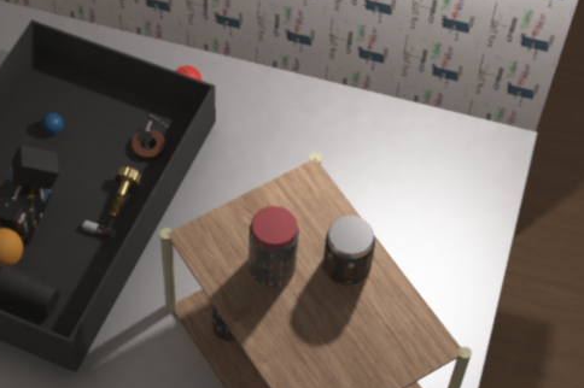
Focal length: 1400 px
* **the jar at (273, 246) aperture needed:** 0.08 m
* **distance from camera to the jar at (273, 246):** 2.18 m
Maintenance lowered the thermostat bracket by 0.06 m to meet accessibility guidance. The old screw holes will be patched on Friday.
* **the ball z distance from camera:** 2.74 m
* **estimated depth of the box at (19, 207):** 2.58 m
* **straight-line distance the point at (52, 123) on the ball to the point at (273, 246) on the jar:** 0.72 m
